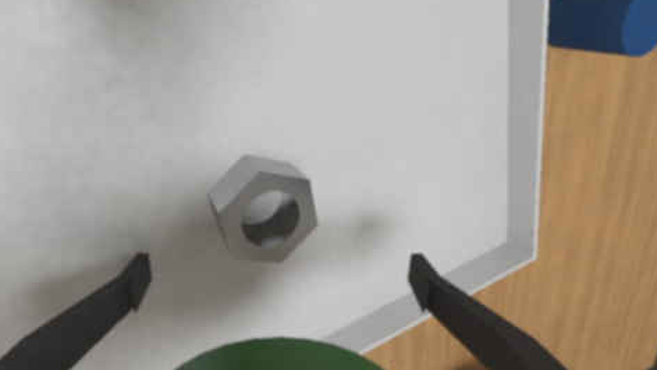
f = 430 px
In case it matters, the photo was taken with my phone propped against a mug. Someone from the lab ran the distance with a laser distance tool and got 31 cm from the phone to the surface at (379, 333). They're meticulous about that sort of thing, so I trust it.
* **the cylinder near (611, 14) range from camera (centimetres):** 26
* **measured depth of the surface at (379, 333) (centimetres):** 31
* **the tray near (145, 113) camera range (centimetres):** 19.8
